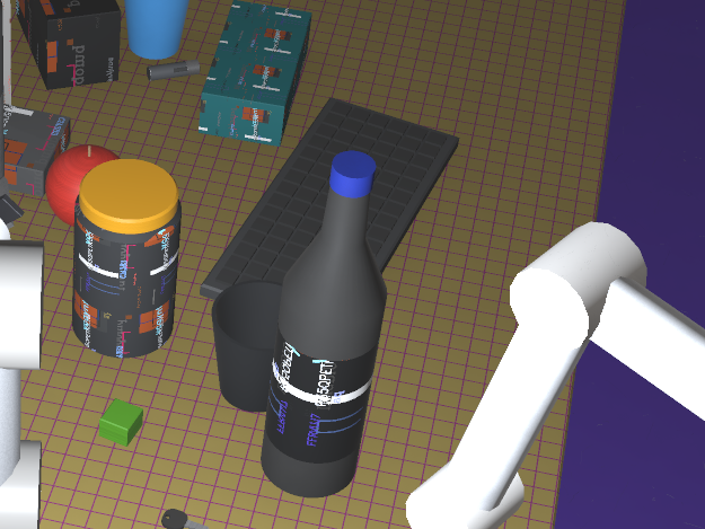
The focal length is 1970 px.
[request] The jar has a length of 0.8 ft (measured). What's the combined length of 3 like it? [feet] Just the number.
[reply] 2.4
